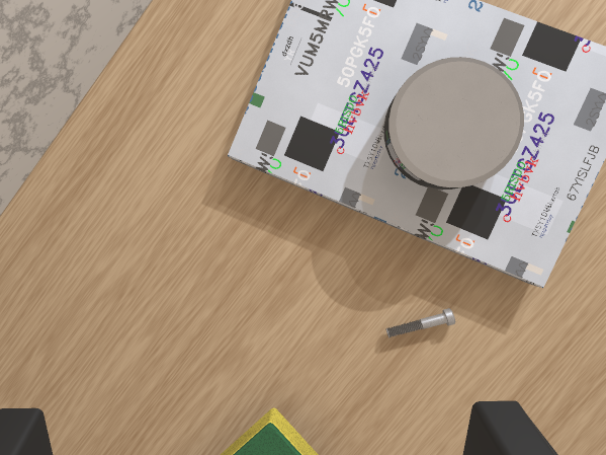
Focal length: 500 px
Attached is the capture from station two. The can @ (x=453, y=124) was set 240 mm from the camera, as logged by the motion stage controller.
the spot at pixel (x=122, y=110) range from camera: 287 mm.
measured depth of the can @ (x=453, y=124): 240 mm.
